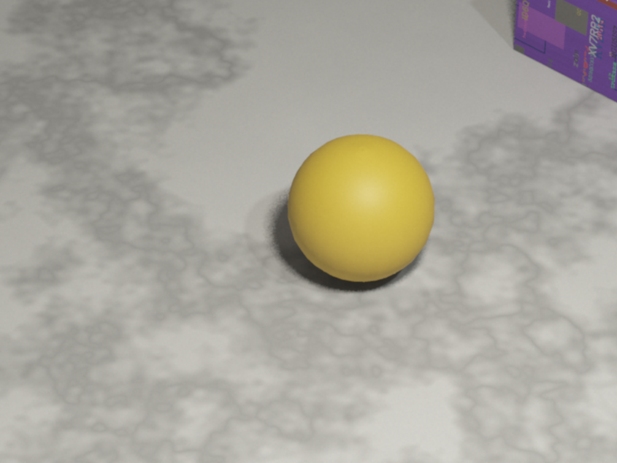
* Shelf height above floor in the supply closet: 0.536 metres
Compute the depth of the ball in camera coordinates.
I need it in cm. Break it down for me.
True size ≈ 6.6 cm
Edge pixels: (287, 207), (434, 207)
Size in pixels = 434 − 287 = 147 px
Focal length ≈ 2380 px
Depth = focal length × true size ÷ size in pixels = 2380 × 6.6 ÷ 147 = 106.9 cm
